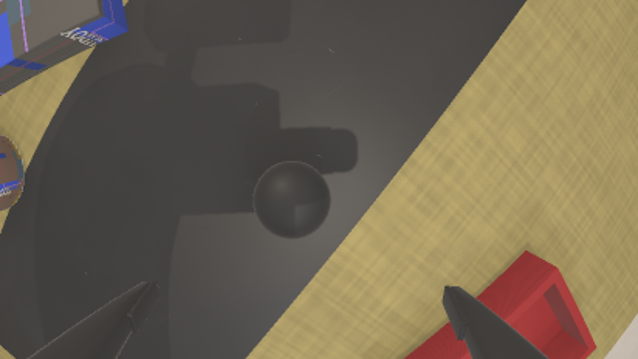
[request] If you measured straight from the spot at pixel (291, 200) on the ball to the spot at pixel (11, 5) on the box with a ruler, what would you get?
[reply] Estimated: 203 mm.
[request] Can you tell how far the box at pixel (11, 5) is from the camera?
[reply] I'd say 156 mm.
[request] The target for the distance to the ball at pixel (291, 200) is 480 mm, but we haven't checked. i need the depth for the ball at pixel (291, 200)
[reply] That's 188 mm.
